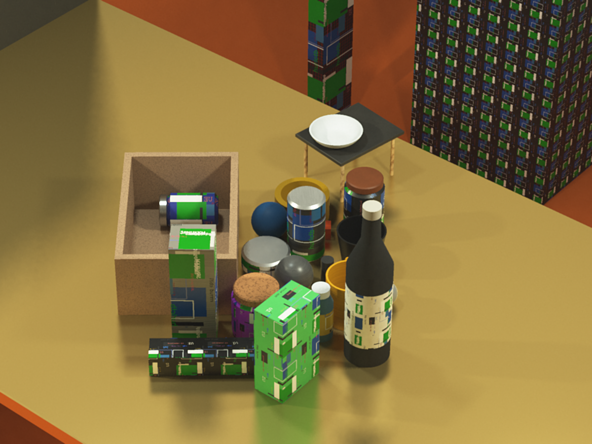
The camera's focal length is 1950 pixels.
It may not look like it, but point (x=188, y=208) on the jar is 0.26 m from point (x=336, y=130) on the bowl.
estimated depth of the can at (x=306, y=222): 2.74 m
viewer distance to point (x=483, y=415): 2.54 m
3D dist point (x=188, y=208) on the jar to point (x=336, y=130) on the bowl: 0.26 m
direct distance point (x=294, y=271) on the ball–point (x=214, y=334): 0.15 m
